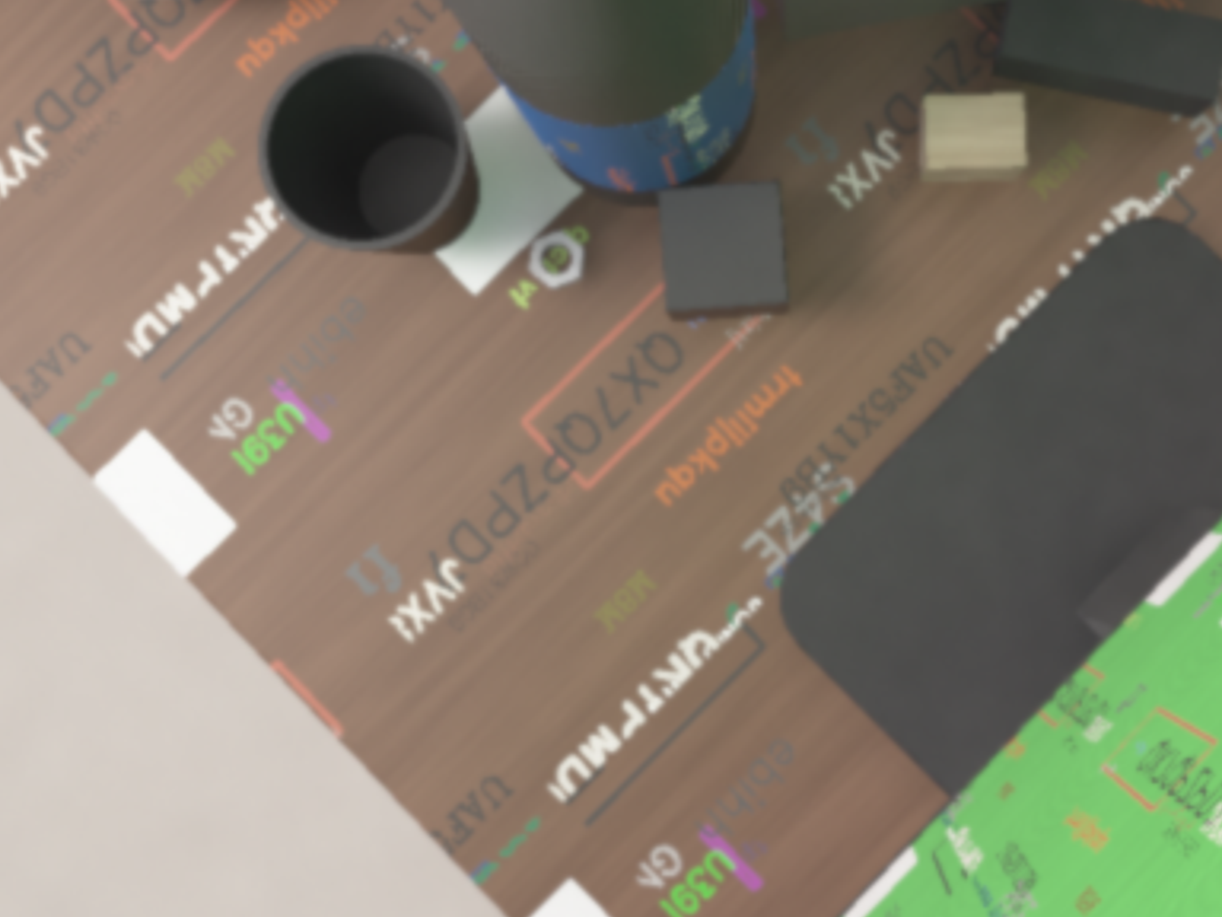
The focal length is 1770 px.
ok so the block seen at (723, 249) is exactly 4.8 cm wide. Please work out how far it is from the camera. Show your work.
Actual size = 4.8 cm (from the question)
Edges: (664, 255), (785, 247)
Size in pixels = sqrt((785 - 664)**2 + (255 - 247)**2) = 121 px
Distance = focal length * actual size / size in pixels = 1770 * 4.8 / 121 = 70.2 cm
